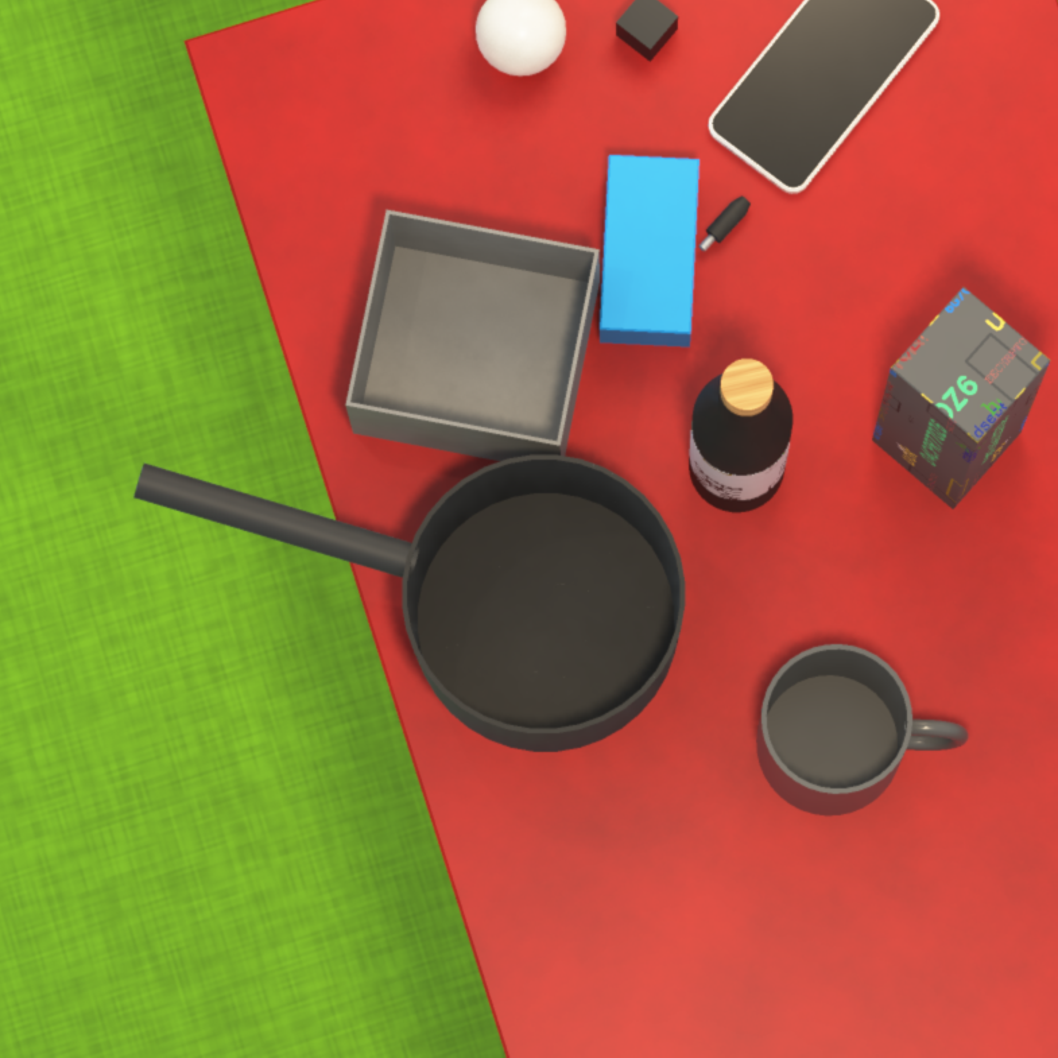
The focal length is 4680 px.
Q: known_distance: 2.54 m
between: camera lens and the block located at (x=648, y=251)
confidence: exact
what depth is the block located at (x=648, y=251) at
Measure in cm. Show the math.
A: Distance from the camera ≈ 254.0 cm (as stated)
There's nothing to calculate: the depth is 254.0 cm.
